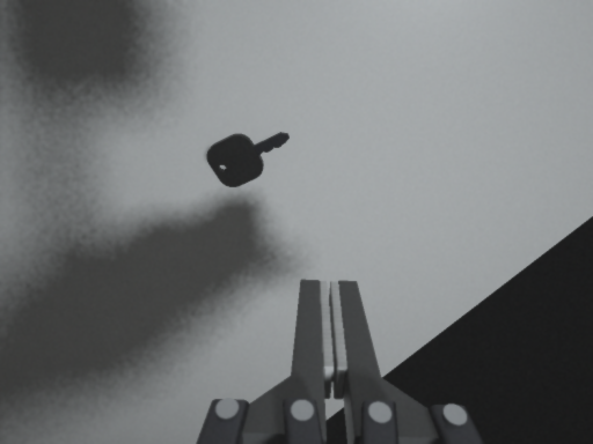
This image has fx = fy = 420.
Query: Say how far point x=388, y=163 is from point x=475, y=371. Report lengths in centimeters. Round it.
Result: 134 centimetres
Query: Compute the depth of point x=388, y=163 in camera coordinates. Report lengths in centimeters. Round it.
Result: 22 centimetres
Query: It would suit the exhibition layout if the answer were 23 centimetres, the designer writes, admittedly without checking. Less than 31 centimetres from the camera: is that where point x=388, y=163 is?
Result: yes
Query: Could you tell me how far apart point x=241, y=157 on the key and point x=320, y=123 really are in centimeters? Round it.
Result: 4 centimetres
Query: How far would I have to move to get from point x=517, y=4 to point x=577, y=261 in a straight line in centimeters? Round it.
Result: 114 centimetres
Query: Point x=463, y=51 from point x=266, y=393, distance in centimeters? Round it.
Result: 18 centimetres
